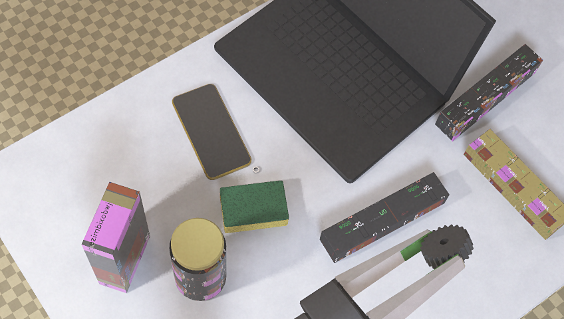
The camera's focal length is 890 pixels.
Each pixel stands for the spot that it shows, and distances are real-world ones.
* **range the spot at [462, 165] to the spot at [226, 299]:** 0.425m
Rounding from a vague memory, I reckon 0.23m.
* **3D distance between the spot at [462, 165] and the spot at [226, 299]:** 0.425m
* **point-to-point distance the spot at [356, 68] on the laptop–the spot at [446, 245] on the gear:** 0.523m
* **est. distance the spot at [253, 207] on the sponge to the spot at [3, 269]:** 0.828m
